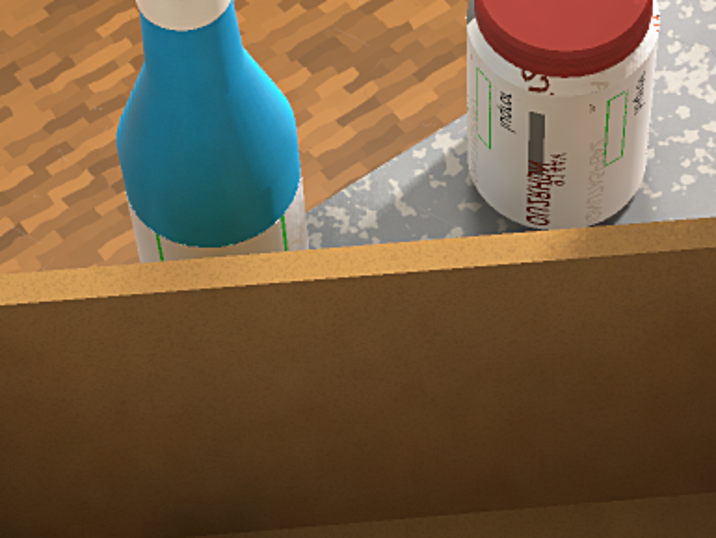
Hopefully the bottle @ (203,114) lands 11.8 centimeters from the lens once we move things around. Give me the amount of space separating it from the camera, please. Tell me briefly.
Roughly 83.1 centimeters.
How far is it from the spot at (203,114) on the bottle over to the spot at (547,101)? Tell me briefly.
Close to 15.4 centimeters.
